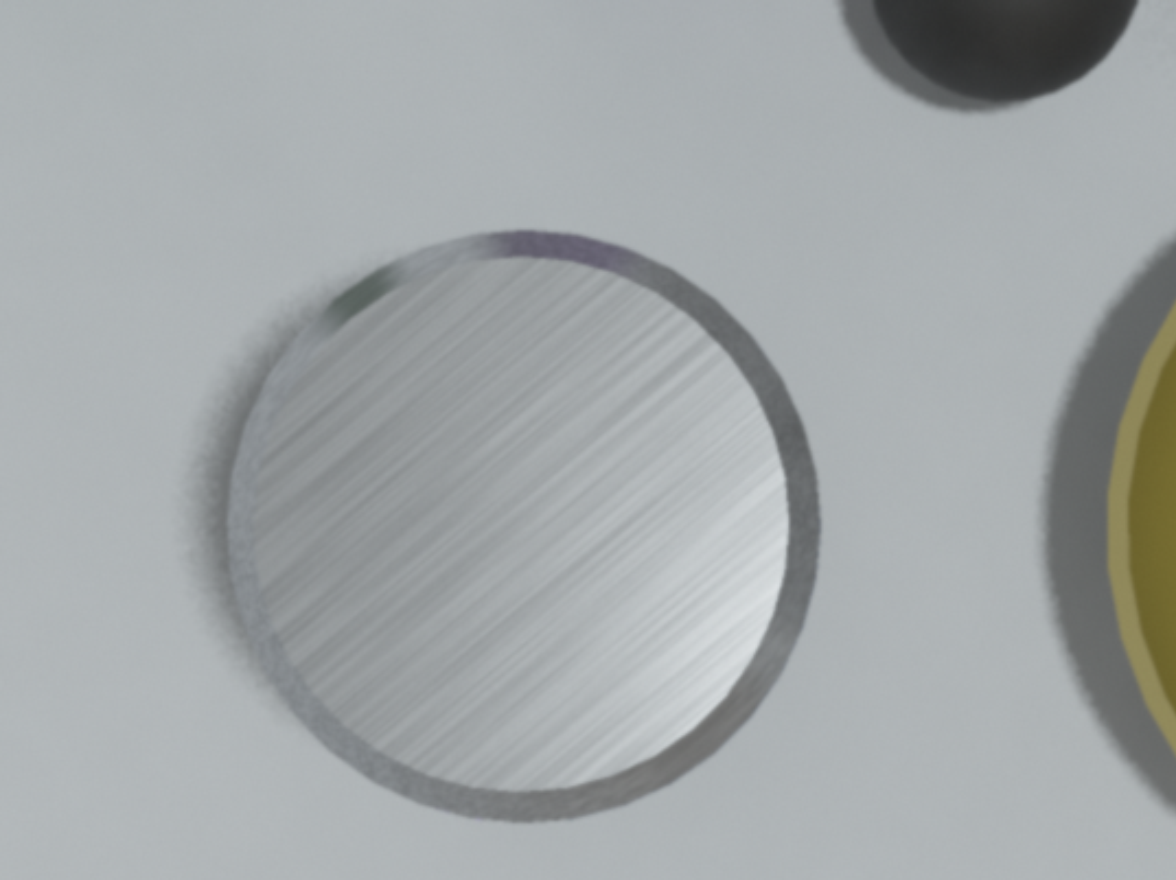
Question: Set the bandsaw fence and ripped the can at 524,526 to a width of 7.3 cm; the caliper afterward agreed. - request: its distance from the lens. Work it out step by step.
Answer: True span ~ 7.3 cm (as stated)
Edges: (314, 734), (732, 317)
Span in the image = sqrt((732 - 314)**2 + (734 - 317)**2) = 590 px
Focal length ~ 2970 px
Distance from the camera = focal length * true span / span in the image = 2970 * 7.3 / 590 = 36.7 cm
